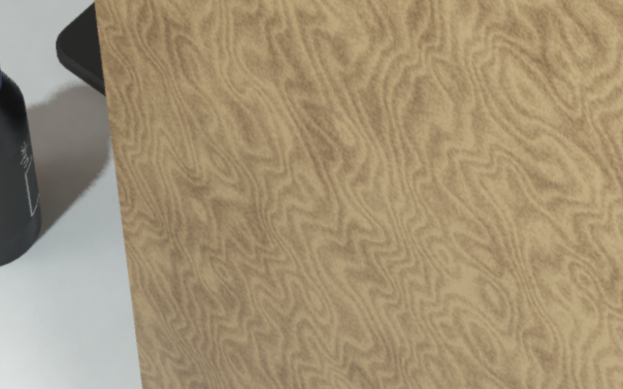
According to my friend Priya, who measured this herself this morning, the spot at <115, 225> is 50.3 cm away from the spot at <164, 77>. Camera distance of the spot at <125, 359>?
The depth is 212.1 cm.
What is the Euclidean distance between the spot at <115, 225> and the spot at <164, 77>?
50.3 cm, as you mentioned.
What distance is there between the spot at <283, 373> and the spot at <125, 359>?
37.6 cm
